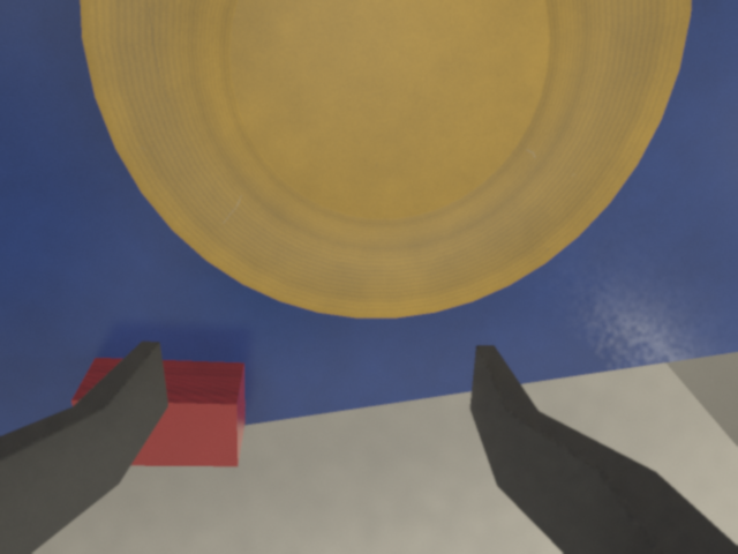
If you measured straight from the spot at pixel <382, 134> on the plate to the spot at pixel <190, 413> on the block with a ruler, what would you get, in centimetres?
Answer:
Approximately 15.1 cm
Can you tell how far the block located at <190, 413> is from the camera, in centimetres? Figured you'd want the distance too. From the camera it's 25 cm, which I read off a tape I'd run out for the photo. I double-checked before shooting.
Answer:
25 cm
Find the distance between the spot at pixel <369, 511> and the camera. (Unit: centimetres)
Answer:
Approximately 63.8 cm
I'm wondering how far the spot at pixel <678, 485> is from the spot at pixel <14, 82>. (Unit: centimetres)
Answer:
Approximately 74.4 cm
